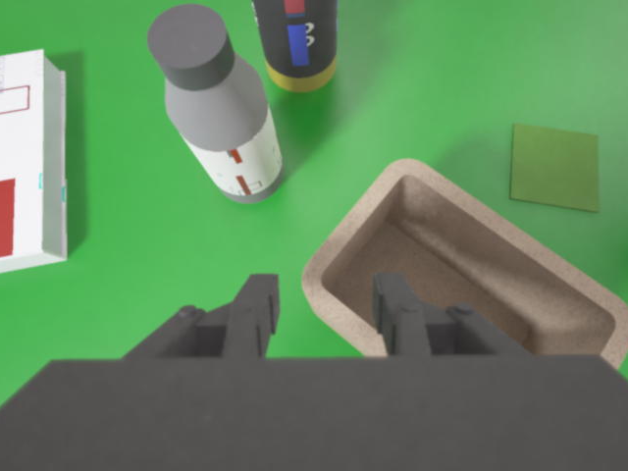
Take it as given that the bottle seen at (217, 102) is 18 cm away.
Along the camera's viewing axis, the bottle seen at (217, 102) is 18 cm out.
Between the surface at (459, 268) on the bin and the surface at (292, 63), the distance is 18.5 cm.
